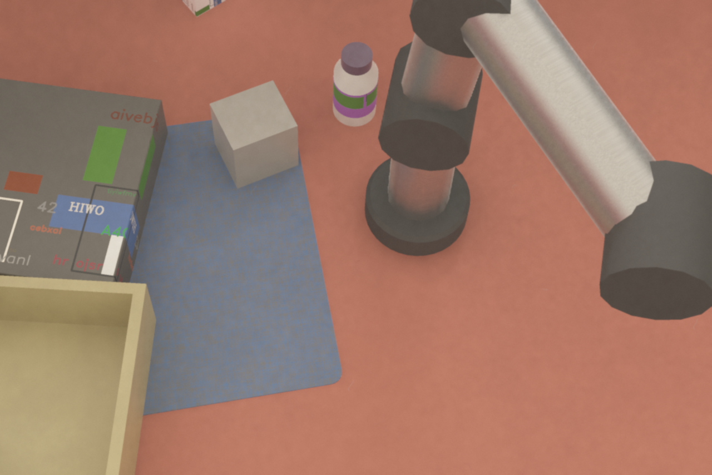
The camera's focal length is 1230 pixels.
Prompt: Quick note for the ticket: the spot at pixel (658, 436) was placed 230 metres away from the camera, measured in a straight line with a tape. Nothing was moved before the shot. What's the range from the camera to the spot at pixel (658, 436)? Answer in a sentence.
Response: That 230 metres doesn't fit this picture. I'd estimate 1.092 metres.

